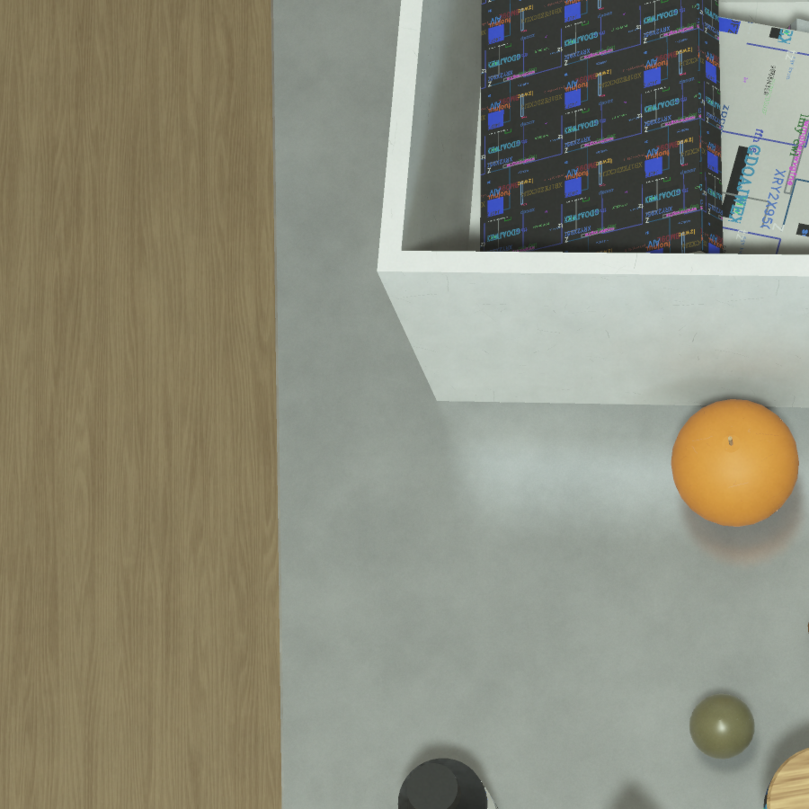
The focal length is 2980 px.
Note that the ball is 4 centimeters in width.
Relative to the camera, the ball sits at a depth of 184 centimeters.
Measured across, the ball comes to 4 centimeters.
